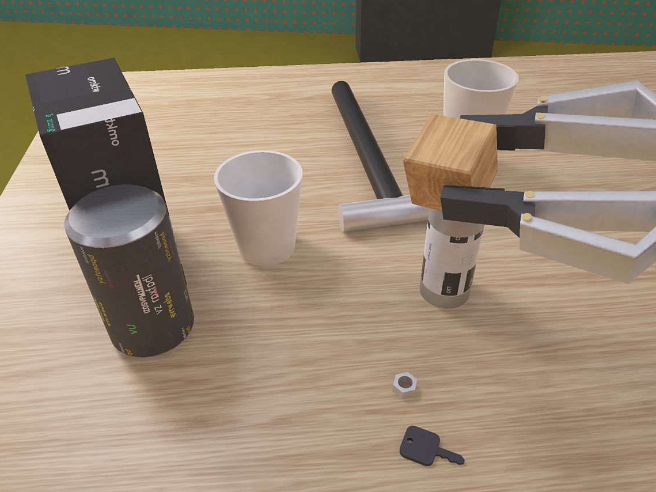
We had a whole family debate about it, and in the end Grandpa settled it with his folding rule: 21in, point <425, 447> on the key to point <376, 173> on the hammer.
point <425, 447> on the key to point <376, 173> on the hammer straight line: 21in
